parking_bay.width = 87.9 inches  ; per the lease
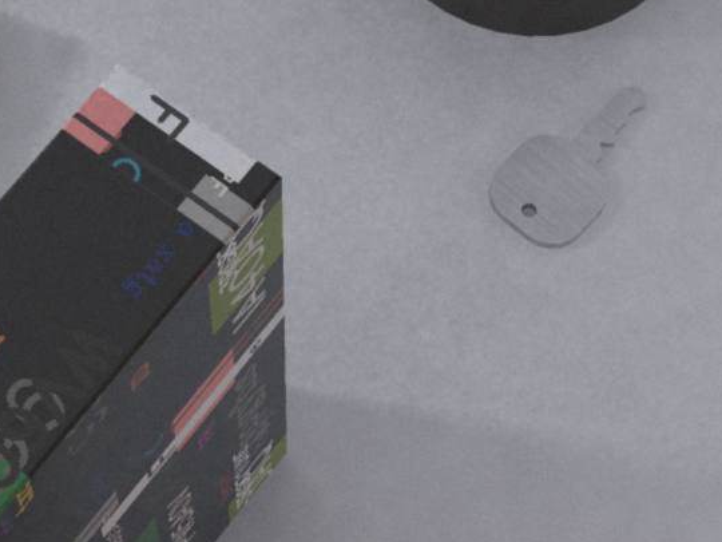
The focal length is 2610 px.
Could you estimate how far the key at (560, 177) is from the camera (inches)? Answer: 26.2 inches
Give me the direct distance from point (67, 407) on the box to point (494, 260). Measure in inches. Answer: 8.4 inches
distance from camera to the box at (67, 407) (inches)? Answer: 18.4 inches
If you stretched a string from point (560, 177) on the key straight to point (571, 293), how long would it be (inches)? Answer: 1.2 inches
